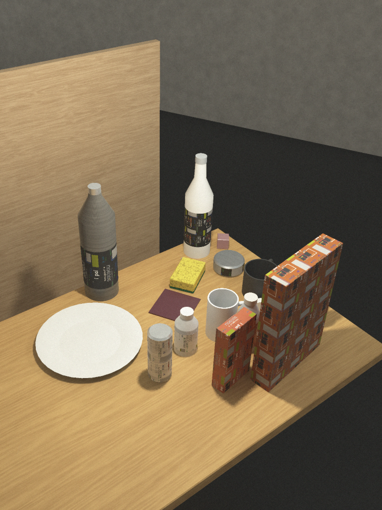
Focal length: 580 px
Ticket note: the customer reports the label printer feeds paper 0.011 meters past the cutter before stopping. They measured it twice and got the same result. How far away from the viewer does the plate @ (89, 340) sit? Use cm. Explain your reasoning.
Physical size ≈ 24.4 cm
Endpoints: (36, 340), (142, 340)
Size in the image = 142 - 36 = 106 px
Distance from the camera = focal length · physical size / size in the image = 580 · 24.4 / 106 = 133.5 cm
